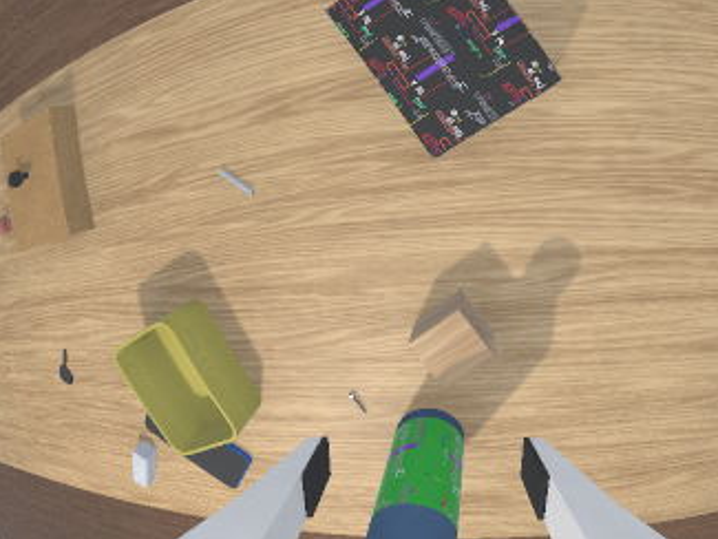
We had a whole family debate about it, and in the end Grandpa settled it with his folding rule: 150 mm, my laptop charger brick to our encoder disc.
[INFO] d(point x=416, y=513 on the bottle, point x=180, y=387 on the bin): 317 mm
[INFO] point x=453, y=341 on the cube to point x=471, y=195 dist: 115 mm
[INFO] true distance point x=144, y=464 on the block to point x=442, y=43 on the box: 573 mm
